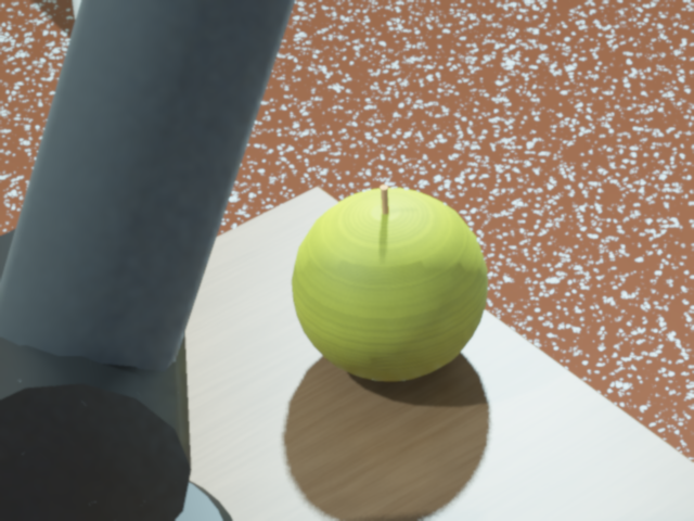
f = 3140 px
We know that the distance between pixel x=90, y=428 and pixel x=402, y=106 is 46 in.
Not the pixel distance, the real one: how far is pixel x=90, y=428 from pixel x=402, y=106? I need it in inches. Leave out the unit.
46
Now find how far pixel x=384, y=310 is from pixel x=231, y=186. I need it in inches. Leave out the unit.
5.2
